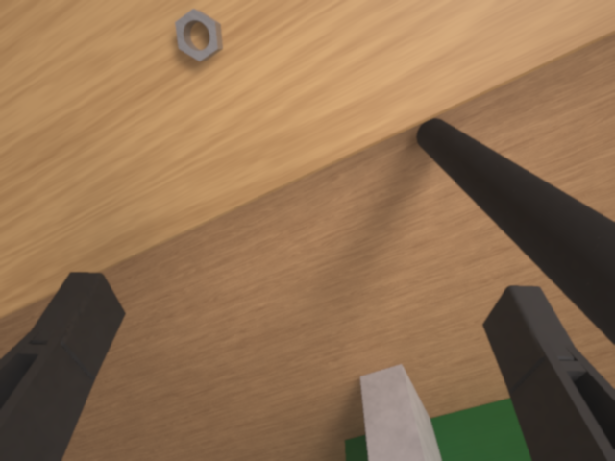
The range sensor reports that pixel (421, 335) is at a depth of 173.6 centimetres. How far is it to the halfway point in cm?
86.8
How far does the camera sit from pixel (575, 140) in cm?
128.5
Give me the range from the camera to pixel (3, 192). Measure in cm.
29.7
